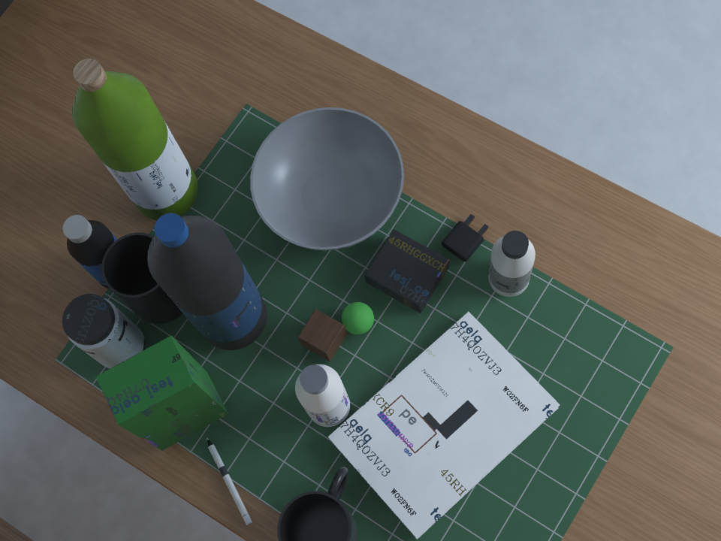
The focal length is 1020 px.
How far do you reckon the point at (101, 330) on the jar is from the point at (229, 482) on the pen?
237 millimetres
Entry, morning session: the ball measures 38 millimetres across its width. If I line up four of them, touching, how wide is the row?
152 millimetres
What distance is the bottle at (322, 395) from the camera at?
1105 millimetres
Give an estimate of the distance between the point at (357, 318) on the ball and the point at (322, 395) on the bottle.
144 millimetres
